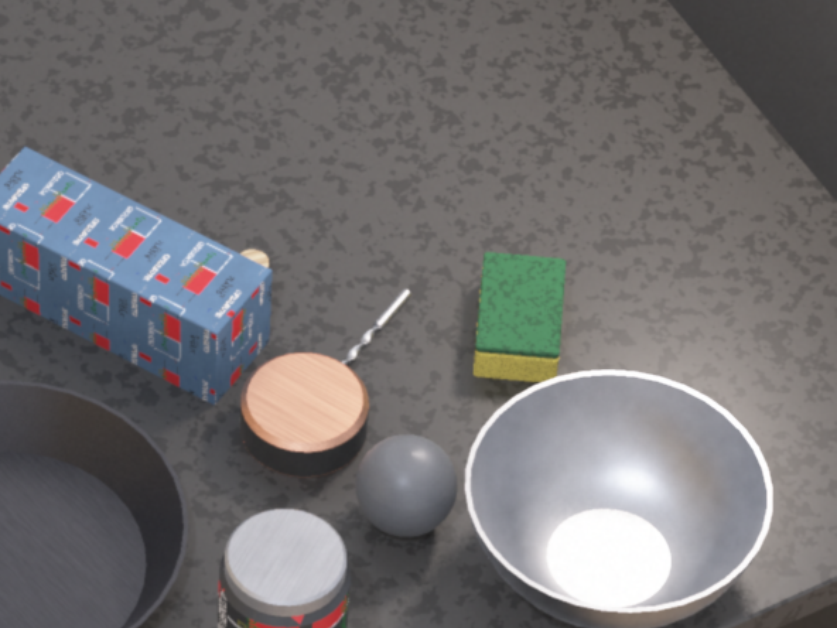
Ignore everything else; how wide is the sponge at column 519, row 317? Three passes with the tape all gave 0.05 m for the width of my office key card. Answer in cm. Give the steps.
Distance ~ 292.0 cm
Edge pixels: (478, 314), (559, 321)
Span in pixels = sqrt((559 - 478)**2 + (321 - 314)**2) = 81 px
Focal length ~ 4340 px
True span = distance * span in pixels / focal length = 292.0 * 81 / 4340 = 5.4 cm
